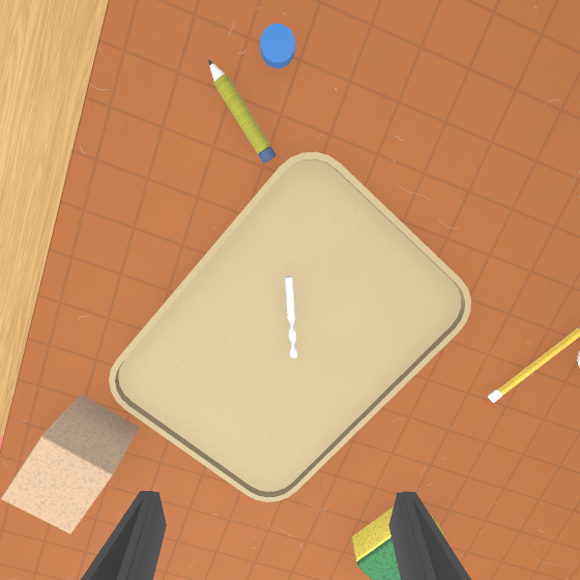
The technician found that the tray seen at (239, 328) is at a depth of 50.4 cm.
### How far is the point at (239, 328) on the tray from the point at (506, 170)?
~36.4 cm

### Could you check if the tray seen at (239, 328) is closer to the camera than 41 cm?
No

